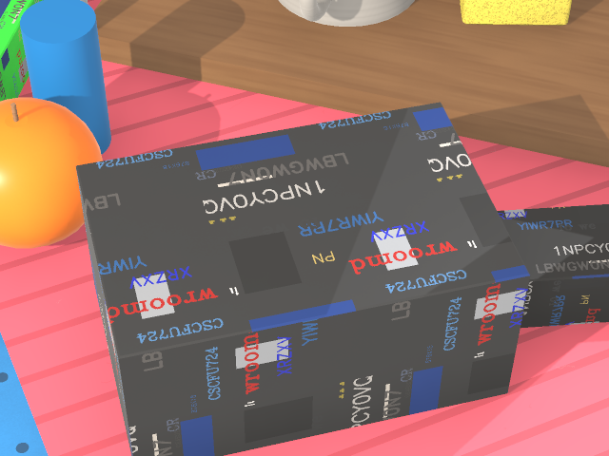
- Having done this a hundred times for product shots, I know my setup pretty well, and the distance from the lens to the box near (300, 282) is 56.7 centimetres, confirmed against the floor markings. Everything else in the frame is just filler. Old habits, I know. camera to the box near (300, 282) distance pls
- The depth is 56.7 centimetres.
